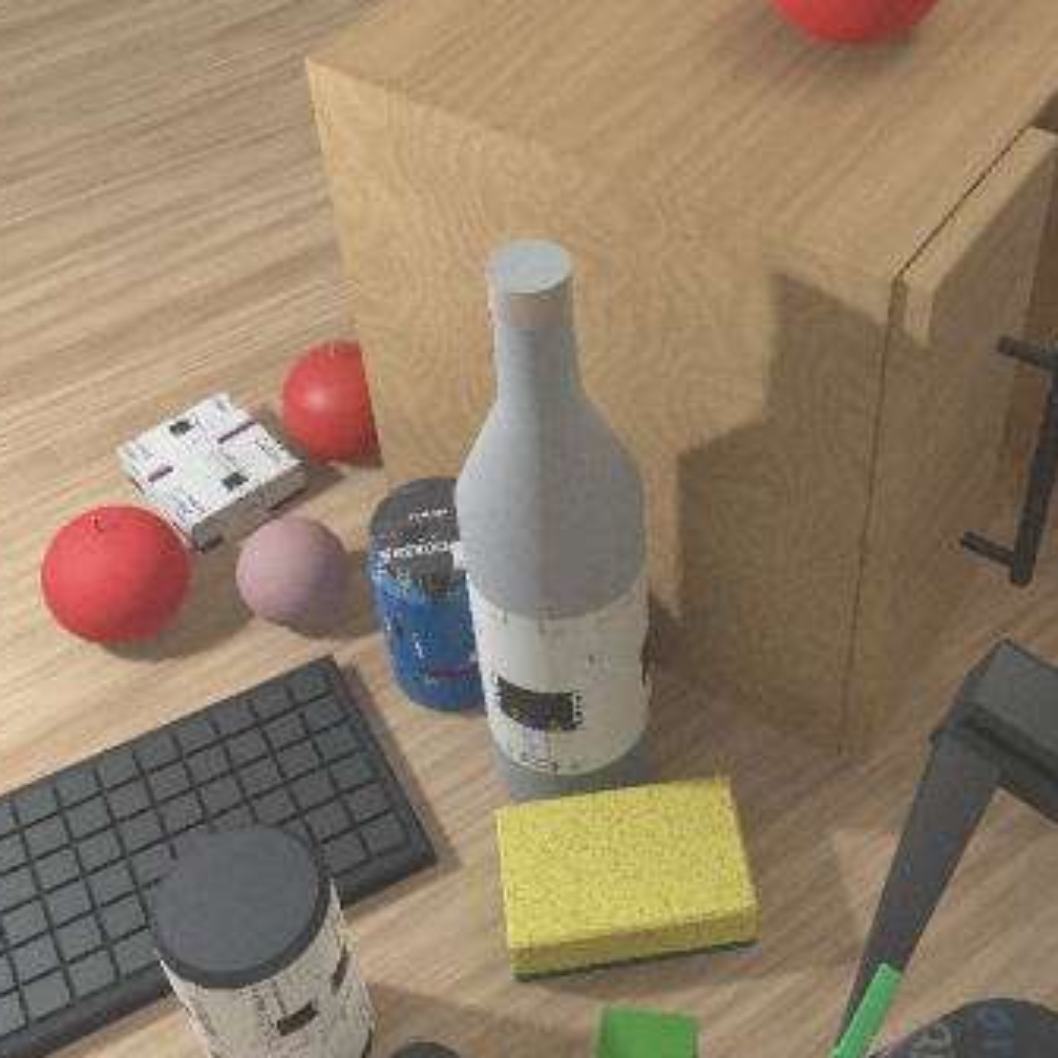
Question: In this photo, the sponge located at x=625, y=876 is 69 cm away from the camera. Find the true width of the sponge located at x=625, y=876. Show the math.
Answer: Depth ≈ 69.0 cm (from the question)
Edges: (612, 792), (638, 960)
Size in the image = √((638 - 612)² + (960 - 792)²) = 170 px
Focal length ≈ 1570 px
Real size = depth × size in the image / focal length = 69.0 × 170 / 1570 = 7.5 cm
